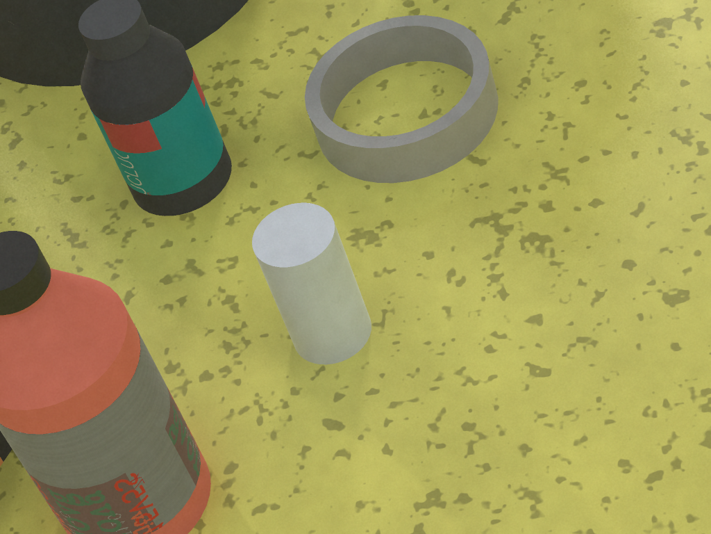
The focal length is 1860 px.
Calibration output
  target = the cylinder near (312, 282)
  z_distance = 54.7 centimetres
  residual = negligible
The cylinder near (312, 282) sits 54.7 centimetres from the camera.
